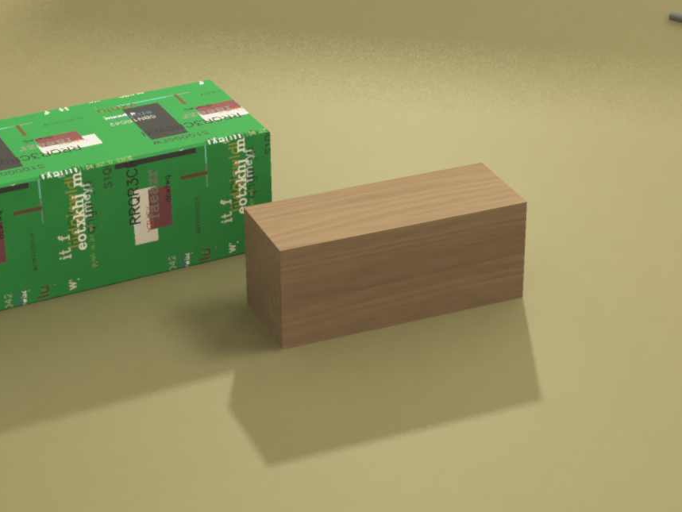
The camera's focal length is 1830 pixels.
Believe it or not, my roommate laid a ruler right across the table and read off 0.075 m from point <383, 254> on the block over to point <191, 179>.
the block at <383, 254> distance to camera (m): 0.566
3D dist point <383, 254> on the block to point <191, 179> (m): 0.075
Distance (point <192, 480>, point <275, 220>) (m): 0.099
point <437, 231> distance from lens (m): 0.57
